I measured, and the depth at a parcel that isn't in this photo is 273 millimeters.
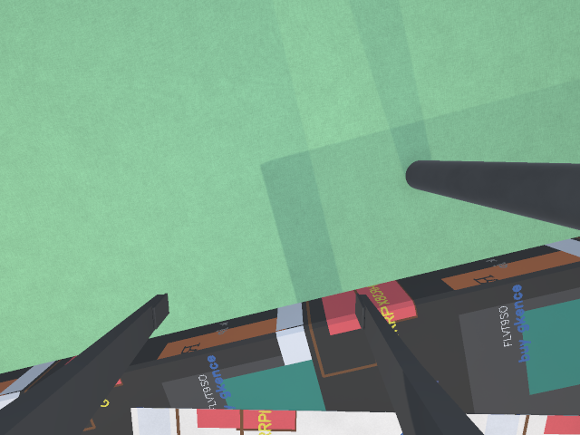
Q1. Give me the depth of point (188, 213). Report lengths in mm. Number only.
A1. 971

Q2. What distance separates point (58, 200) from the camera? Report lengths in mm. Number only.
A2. 964

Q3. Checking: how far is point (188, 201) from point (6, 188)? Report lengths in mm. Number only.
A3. 573

